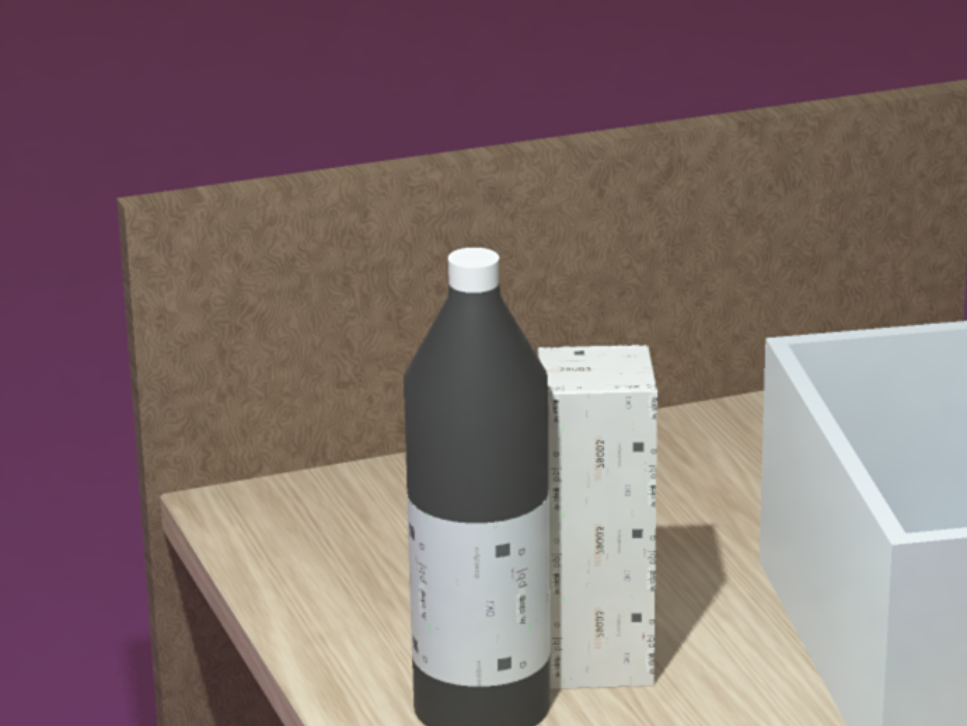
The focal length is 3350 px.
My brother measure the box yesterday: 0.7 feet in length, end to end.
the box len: 0.7 feet.
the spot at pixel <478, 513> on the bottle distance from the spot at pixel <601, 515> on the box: 0.3 feet.
